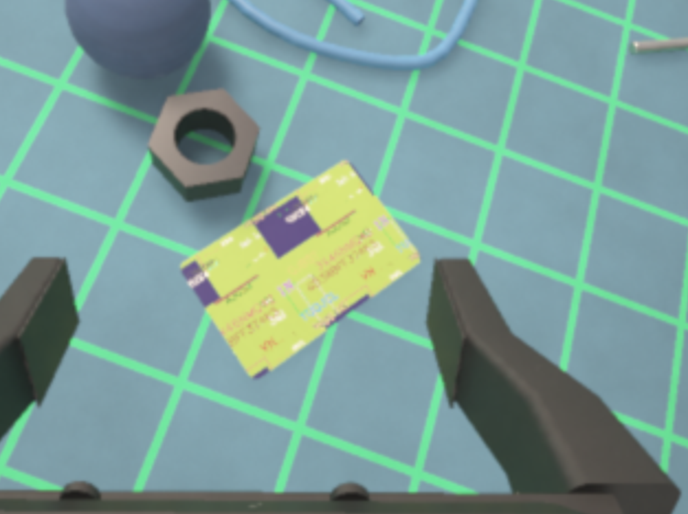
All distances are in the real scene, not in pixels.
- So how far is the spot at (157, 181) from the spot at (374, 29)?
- 0.126 meters
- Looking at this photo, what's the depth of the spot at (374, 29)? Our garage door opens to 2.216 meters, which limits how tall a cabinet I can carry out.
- 0.28 meters
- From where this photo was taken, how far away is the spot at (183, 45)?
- 0.22 meters
